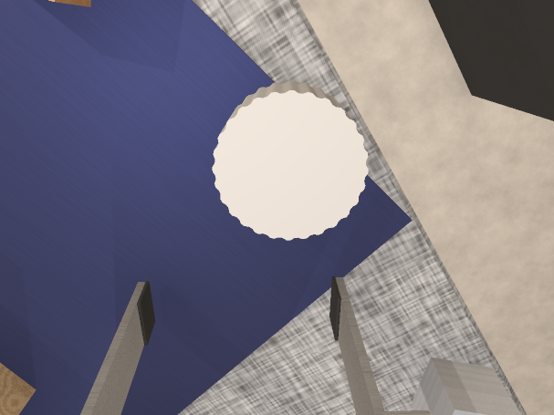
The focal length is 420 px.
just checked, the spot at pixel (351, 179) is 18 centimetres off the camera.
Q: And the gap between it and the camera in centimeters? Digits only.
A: 18
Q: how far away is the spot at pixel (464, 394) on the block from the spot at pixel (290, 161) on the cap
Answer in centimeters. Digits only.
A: 17
